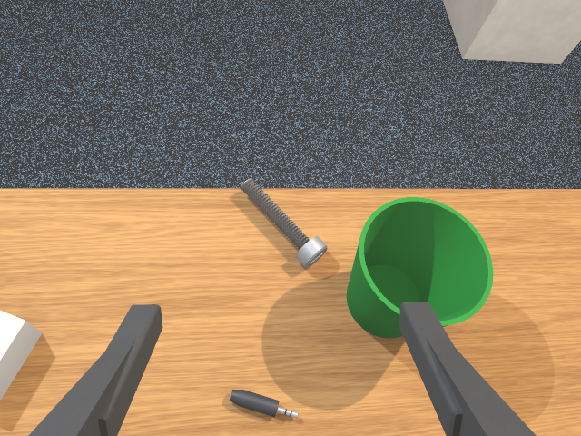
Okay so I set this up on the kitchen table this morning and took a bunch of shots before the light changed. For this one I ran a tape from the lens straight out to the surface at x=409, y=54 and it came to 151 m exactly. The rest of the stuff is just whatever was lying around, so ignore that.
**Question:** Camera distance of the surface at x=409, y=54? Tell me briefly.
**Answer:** Roughly 151cm. The 151 m figure must have the wrong number or unit.

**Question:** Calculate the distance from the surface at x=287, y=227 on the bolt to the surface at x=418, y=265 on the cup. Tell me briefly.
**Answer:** Estimated: 9.9cm.

